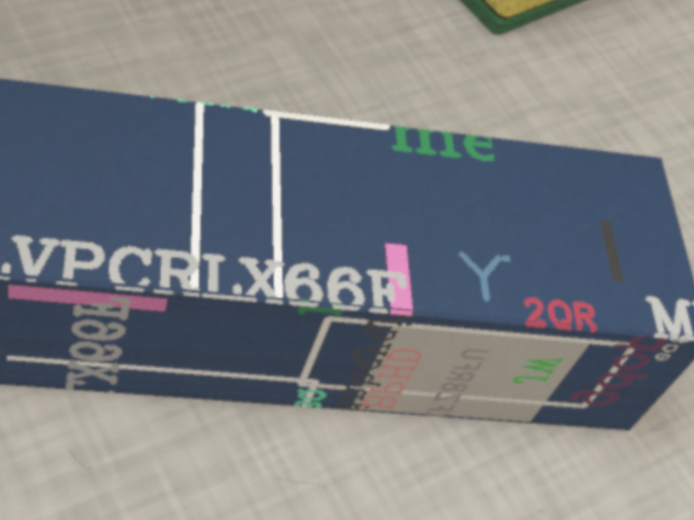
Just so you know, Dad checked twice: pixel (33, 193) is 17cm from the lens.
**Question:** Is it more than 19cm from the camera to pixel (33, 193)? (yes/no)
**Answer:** no

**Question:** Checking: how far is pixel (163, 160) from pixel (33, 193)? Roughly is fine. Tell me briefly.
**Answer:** Straight line: 2cm.

